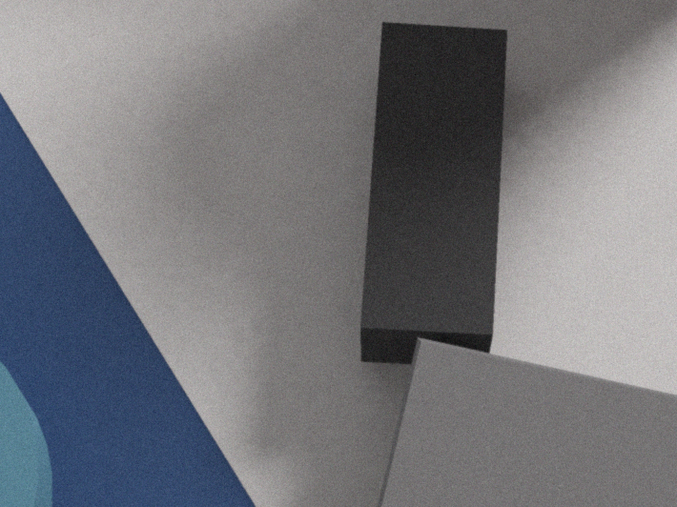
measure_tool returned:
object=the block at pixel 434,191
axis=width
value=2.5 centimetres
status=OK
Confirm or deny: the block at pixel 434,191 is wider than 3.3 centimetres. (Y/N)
N.
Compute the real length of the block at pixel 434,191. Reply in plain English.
The longest visible dimension of the block at pixel 434,191 is 6.4 centimetres.
